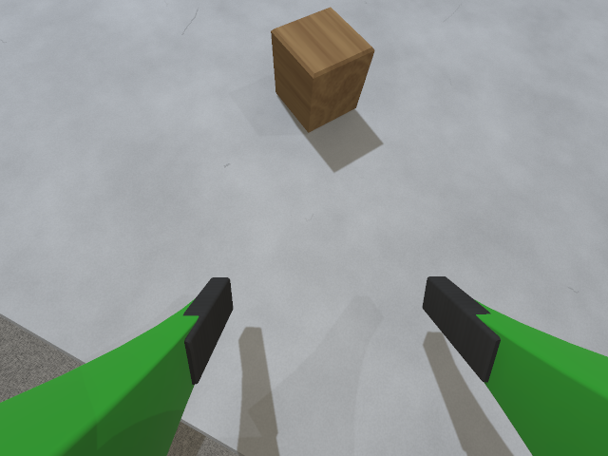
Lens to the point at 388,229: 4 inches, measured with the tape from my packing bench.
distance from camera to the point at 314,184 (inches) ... 4
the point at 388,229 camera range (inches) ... 4
